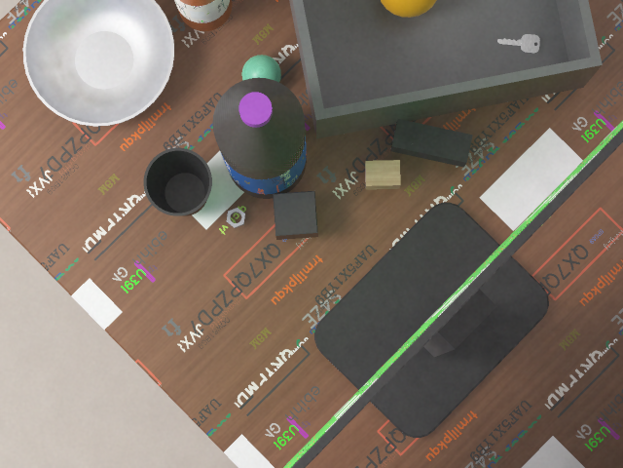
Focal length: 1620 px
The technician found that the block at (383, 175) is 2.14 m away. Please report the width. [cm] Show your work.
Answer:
Distance ≈ 214.0 cm (given)
Endpoints: (365, 175), (399, 174)
Span in pixels = √((399 - 365)² + (175 - 174)²) = 34 px
True span = distance × span in pixels / focal length = 214.0 × 34 / 1620 = 4.5 cm
